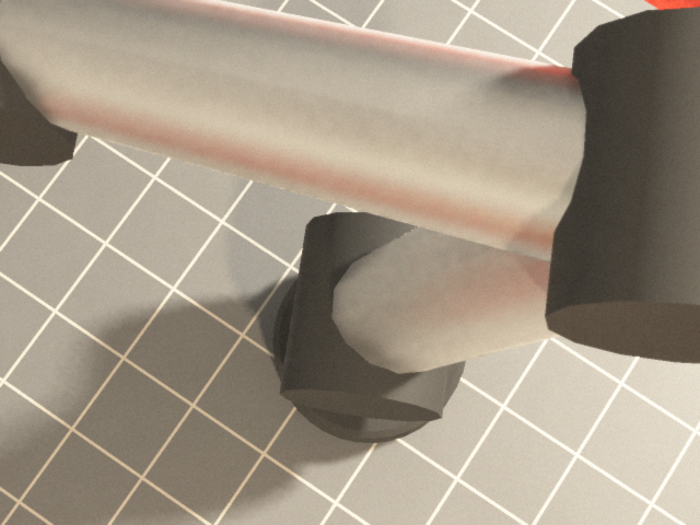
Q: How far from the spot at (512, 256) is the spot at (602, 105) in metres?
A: approximately 0.09 m
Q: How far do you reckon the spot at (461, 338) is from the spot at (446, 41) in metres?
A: approximately 0.357 m
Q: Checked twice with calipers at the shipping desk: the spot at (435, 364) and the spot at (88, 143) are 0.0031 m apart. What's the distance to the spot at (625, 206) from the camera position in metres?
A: approximately 0.411 m
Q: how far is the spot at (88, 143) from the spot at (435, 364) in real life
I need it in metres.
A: About 0.336 m, going by the photo. Is 0.0031 m a typo?
